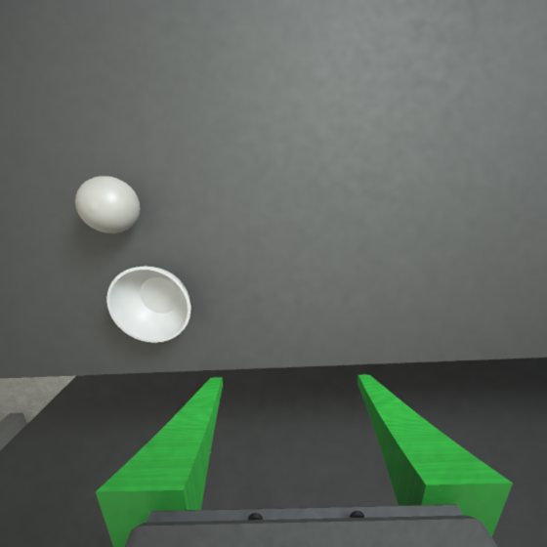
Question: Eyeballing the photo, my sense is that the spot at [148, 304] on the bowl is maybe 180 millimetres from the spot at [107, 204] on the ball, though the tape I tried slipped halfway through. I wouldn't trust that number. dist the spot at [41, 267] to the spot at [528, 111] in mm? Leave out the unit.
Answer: 567

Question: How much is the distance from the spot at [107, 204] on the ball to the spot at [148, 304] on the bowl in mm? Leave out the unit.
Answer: 134

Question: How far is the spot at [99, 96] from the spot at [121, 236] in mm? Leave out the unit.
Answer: 143

